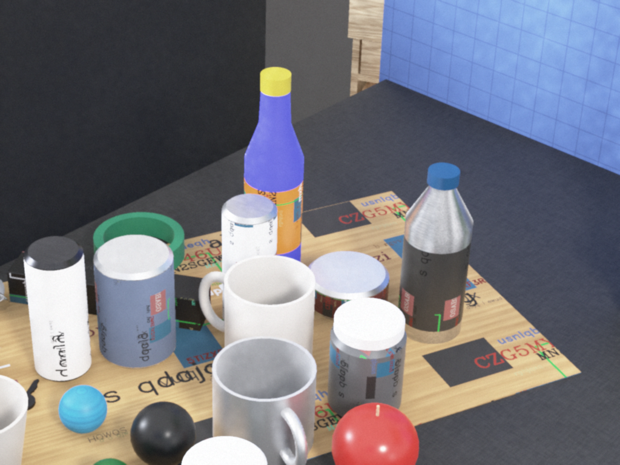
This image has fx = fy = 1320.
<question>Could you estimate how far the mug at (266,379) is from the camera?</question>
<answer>1.202 meters</answer>
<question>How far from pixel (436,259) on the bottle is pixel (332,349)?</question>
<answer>0.147 meters</answer>
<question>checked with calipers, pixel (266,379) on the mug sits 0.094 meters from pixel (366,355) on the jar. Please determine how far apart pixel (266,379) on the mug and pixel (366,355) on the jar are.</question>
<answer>0.094 meters</answer>
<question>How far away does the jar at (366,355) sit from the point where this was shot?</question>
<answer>1.059 meters</answer>
